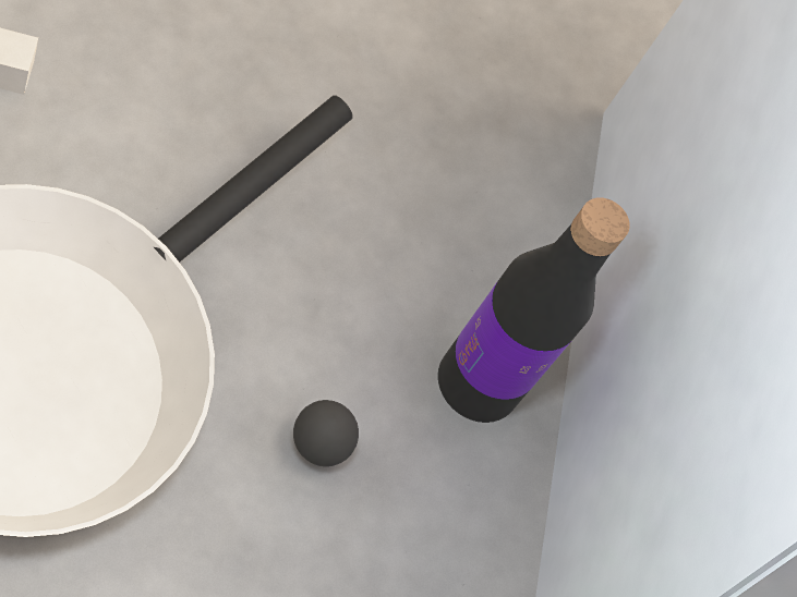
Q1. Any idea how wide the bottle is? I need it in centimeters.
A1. 5.8 centimetres

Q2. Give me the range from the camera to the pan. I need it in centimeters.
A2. 110.5 centimetres

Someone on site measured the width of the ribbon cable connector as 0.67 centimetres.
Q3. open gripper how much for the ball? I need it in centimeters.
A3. 4.1 centimetres

